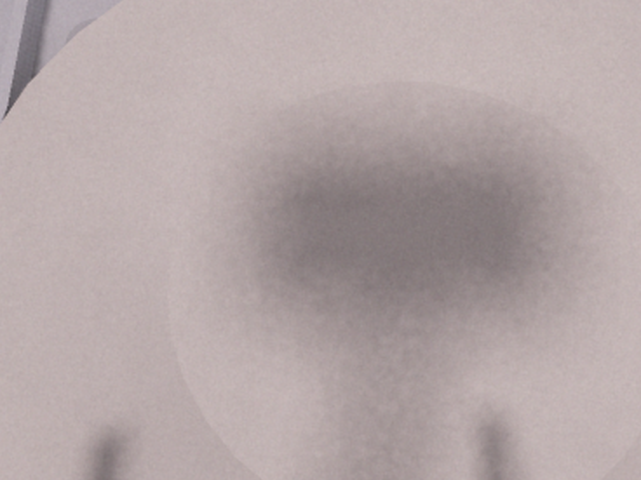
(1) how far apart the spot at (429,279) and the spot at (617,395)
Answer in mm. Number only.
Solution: 50
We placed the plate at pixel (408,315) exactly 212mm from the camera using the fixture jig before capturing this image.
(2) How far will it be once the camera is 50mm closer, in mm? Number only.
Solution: 162
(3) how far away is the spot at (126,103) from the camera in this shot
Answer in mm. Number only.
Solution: 227
